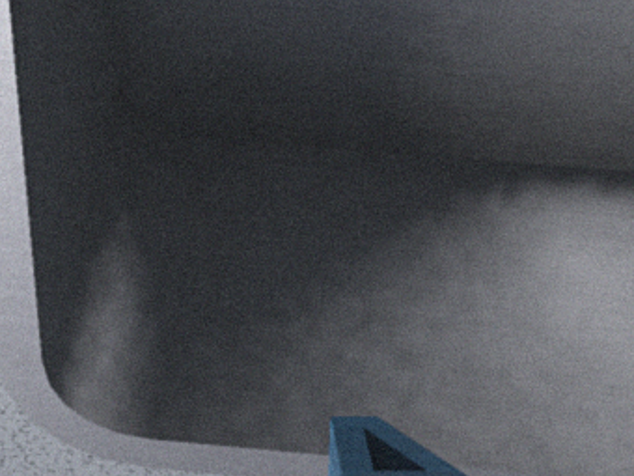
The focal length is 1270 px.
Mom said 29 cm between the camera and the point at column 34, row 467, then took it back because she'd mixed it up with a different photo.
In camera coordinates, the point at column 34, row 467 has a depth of 148 cm.
